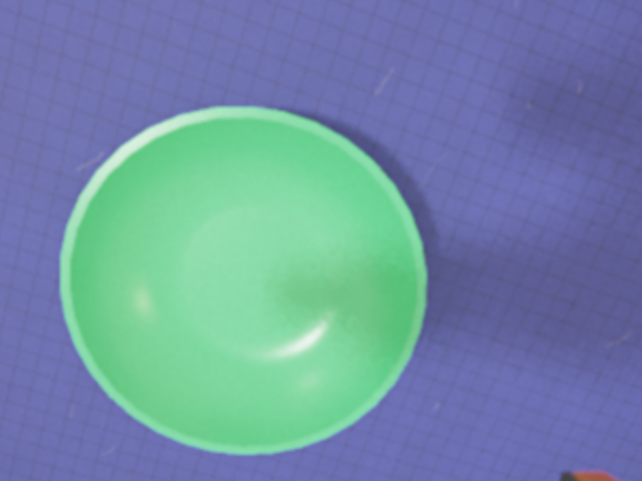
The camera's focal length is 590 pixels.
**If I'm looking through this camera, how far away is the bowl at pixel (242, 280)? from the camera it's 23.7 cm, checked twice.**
23.7 cm.

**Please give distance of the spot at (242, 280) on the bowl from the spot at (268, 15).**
~10 cm.

